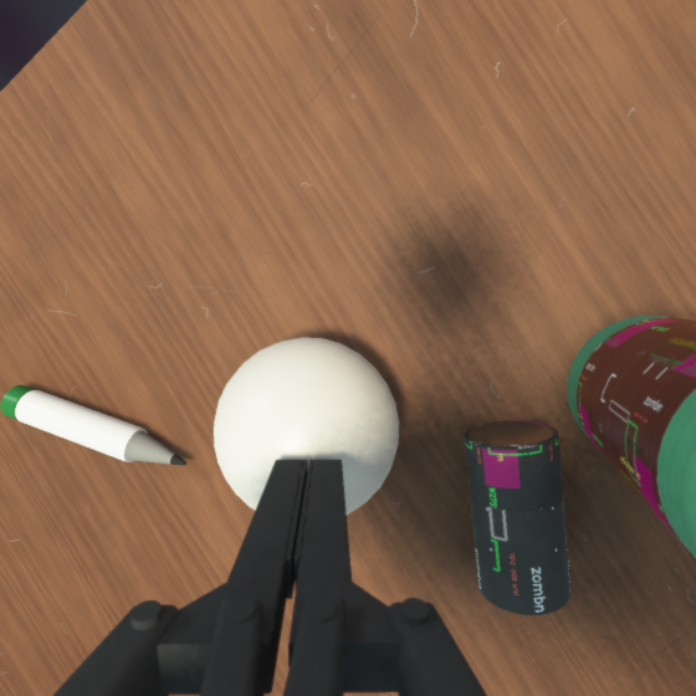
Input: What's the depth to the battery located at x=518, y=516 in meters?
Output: 0.16 metres
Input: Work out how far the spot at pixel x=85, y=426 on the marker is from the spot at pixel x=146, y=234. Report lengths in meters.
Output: 0.093 metres
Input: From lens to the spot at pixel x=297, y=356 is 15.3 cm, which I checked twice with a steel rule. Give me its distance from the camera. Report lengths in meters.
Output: 0.153 metres
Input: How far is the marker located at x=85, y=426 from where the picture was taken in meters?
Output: 0.216 metres
